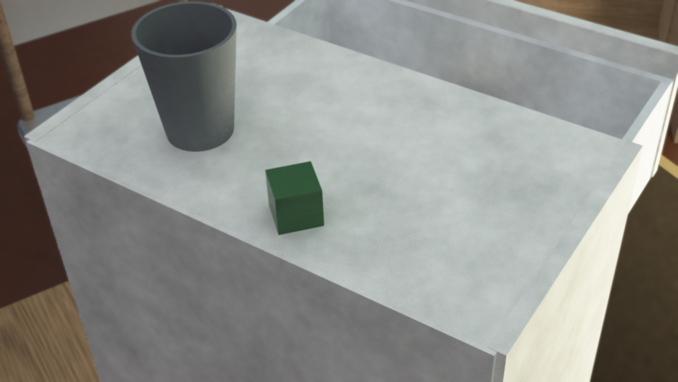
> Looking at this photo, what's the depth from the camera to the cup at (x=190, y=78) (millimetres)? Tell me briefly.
Roughly 656 millimetres.
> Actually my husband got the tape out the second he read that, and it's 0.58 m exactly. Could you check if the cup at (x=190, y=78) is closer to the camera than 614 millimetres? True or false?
true
